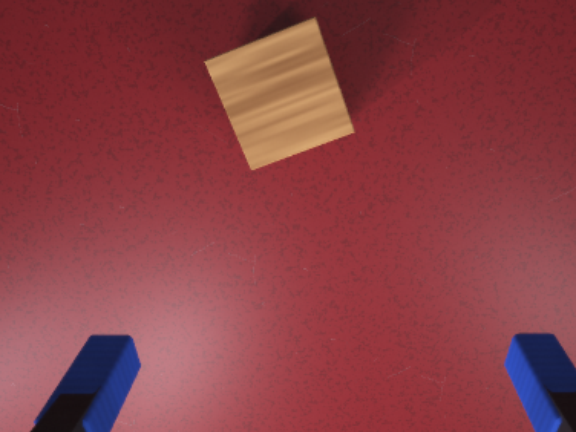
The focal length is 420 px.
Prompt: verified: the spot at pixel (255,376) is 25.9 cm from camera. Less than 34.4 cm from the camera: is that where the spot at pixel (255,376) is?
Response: Yes.

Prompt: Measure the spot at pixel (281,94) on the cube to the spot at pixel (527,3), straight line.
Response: Approx. 12.8 cm.

